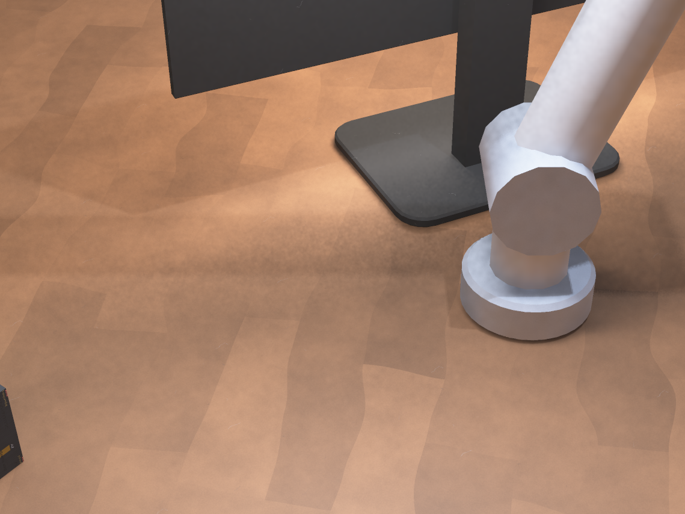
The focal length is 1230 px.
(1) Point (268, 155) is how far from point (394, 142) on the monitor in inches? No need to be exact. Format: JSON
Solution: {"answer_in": 5}
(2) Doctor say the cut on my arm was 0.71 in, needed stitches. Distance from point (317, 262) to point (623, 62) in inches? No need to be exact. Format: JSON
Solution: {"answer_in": 12}
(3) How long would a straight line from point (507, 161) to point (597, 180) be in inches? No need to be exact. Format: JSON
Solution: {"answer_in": 10}
